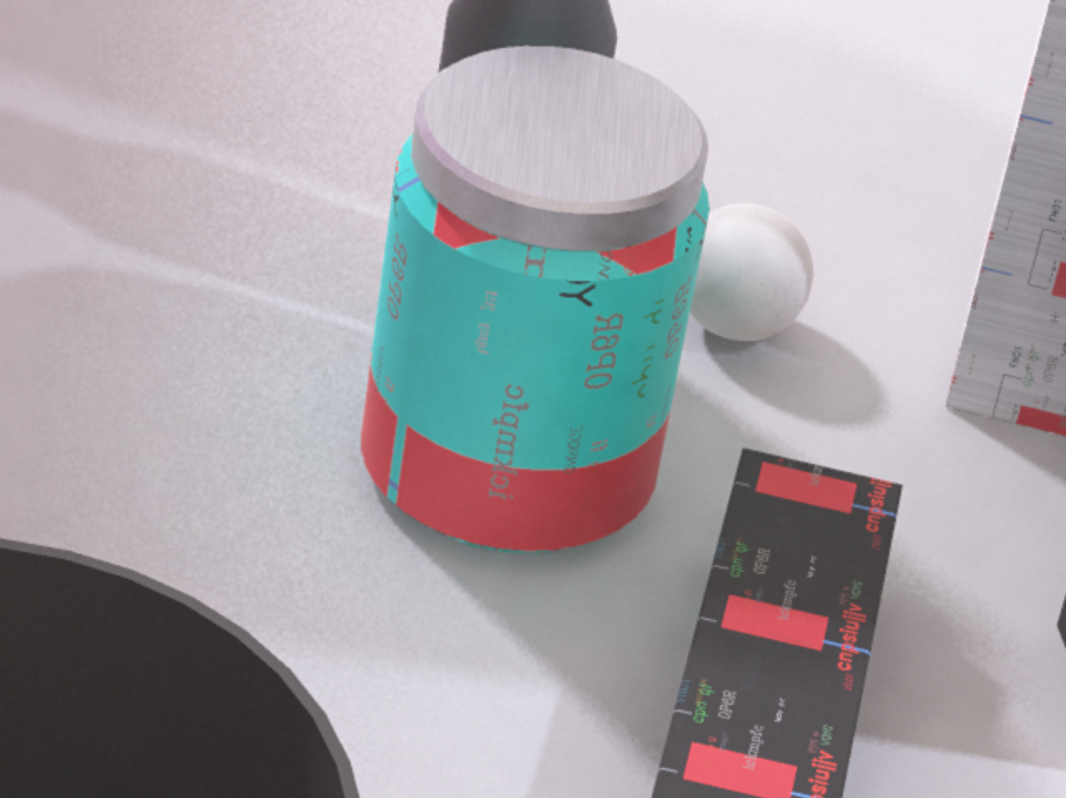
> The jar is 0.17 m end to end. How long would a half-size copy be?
0.085 m.
